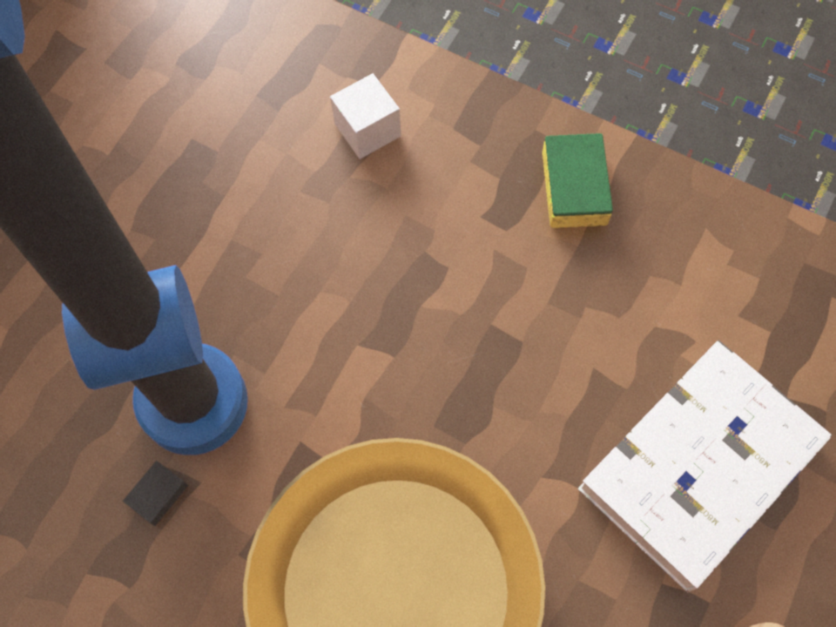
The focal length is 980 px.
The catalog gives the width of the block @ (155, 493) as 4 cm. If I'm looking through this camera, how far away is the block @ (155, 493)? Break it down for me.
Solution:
Physical span ≈ 4.0 cm (your figure)
Edges: (138, 513), (171, 472)
Span in pixels = √((171 - 138)² + (513 - 472)²) = 53 px
Distance from the camera = focal length · physical span / span in pixels = 980 · 4.0 / 53 = 74.0 cm
